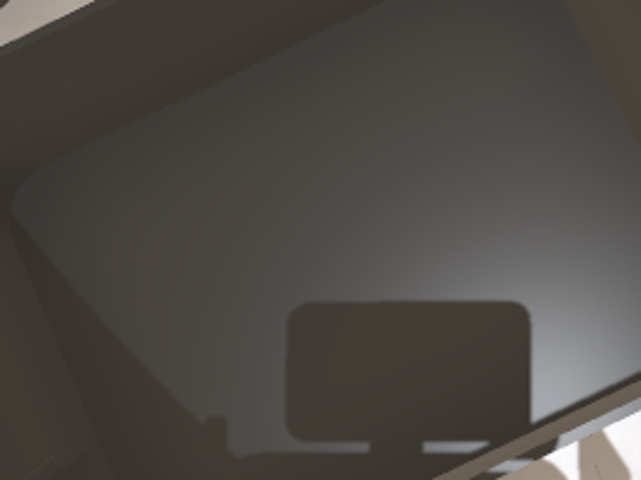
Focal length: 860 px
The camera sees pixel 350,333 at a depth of 31.2 centimeters.
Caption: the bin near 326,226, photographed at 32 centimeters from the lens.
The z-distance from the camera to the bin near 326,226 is 32 centimeters.
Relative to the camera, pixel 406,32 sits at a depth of 32.7 centimeters.
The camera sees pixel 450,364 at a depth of 30.2 centimeters.
